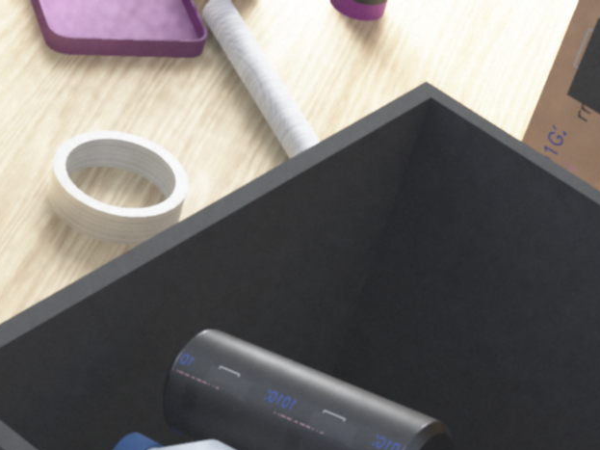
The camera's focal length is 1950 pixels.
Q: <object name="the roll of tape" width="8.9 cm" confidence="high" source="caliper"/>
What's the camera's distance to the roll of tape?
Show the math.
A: Physical size = 8.9 cm (as stated)
Opposite edges: (51, 173), (183, 202)
Size in the image = √((183 − 51)² + (202 − 173)²) = 135 px
Depth = focal length × physical size ÷ size in the image = 1950 × 8.9 ÷ 135 = 128.6 cm
